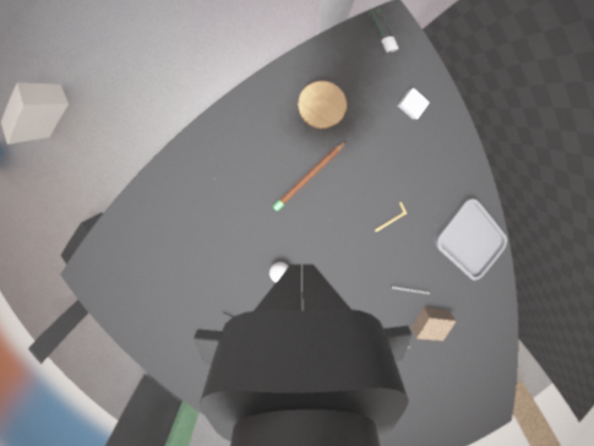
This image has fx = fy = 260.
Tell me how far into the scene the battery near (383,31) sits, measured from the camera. 26.4cm
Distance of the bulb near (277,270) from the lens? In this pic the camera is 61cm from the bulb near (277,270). 61cm
